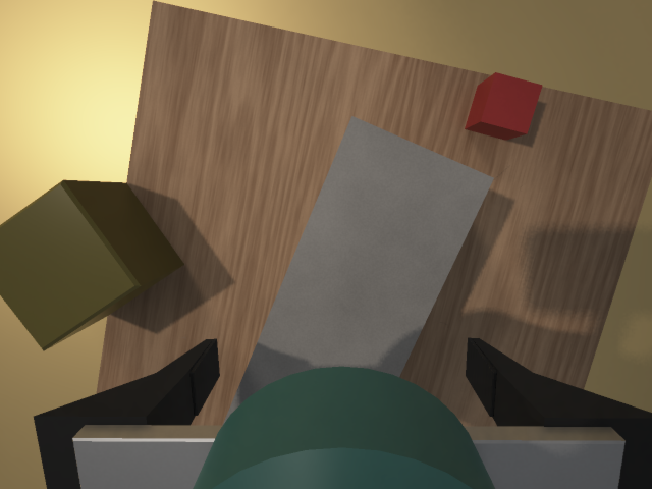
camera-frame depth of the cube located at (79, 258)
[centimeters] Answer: 16.9 centimetres
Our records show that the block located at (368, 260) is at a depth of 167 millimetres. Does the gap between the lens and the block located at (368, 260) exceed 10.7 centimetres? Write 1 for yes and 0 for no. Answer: 1
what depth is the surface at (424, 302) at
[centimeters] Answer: 16.9 centimetres
